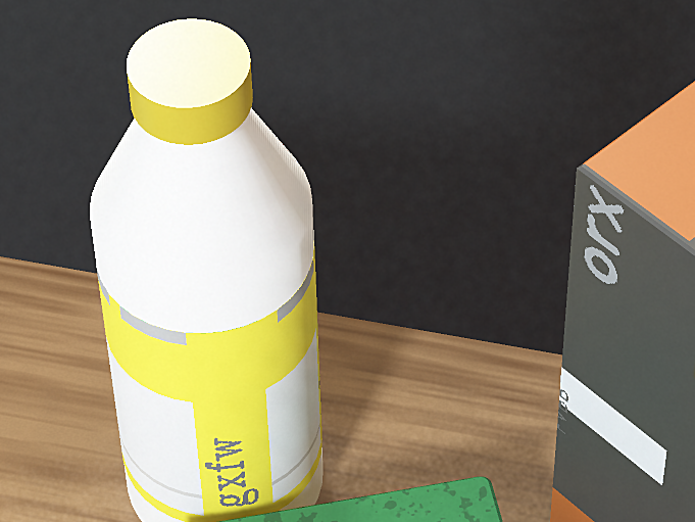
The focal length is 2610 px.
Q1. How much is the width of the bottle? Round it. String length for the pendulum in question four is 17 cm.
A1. 6 cm

